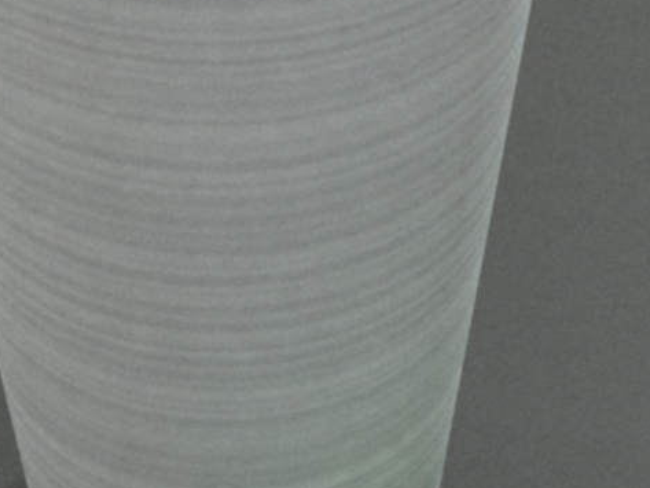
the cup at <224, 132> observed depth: 10 in
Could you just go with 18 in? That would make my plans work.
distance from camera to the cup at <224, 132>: 10 in
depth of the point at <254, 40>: 10 in
